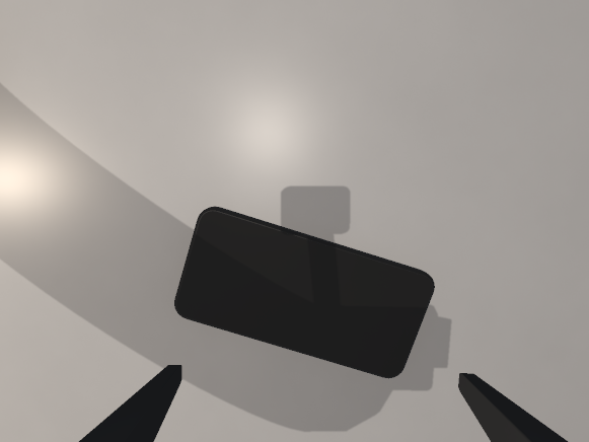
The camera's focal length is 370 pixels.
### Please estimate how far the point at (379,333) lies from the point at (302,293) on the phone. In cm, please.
~5.3 centimetres.

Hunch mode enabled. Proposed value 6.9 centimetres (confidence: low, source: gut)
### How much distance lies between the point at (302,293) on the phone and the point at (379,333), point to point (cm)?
~5.3 centimetres.

